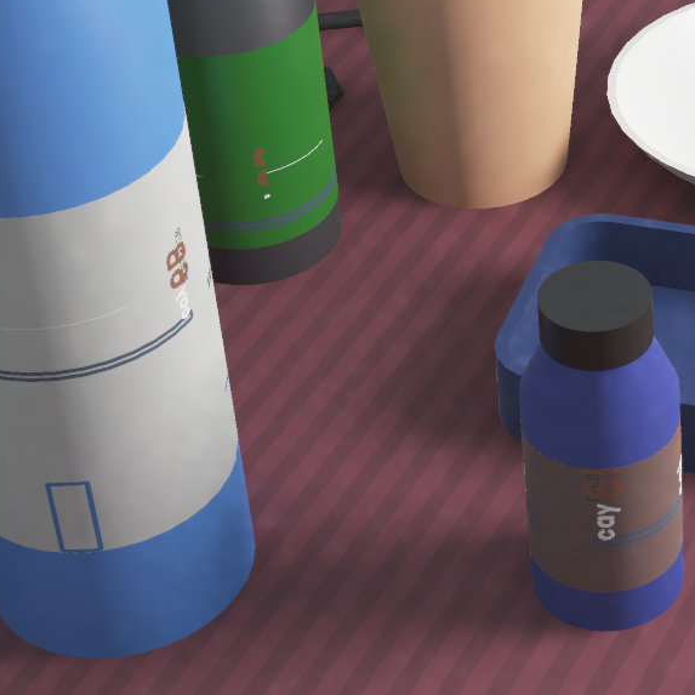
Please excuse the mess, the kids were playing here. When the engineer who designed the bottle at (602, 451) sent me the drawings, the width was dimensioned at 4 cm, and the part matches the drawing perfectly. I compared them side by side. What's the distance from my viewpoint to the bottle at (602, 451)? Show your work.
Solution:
Actual size = 4.0 cm (your figure)
Opposite edges: (523, 448), (681, 443)
Size in pixels = sqrt((681 - 523)**2 + (448 - 443)**2) = 158 px
Focal length ~ 2360 px
Distance from the camera = focal length * actual size / size in pixels = 2360 * 4.0 / 158 = 59.7 cm
